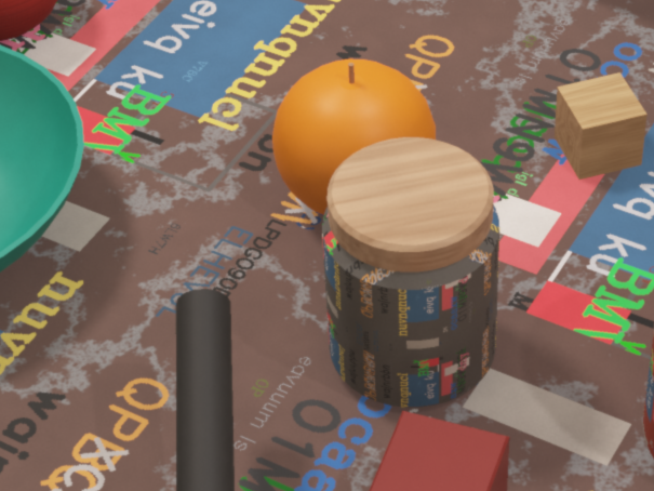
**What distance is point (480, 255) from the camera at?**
72.8 centimeters.

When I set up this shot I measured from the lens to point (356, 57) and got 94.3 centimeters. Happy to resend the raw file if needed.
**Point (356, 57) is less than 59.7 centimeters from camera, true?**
No

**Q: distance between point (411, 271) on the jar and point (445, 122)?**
It comes to 20.3 centimeters.

